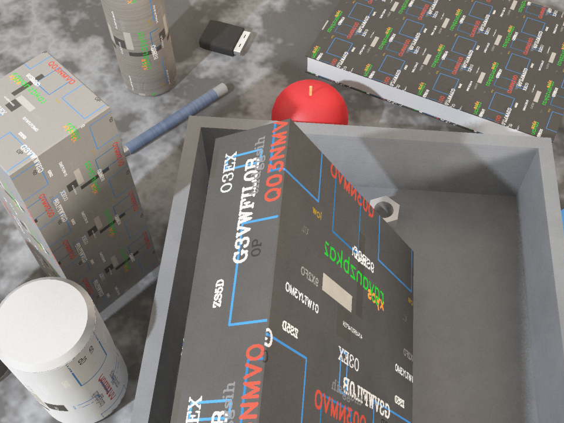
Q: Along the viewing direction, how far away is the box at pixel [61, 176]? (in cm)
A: around 47 cm
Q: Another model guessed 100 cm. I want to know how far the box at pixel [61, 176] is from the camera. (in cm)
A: around 47 cm
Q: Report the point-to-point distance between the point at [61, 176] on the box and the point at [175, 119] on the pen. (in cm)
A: around 24.9 cm
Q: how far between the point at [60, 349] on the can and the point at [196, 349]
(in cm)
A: around 11.5 cm
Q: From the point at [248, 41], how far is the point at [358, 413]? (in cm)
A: around 44.1 cm
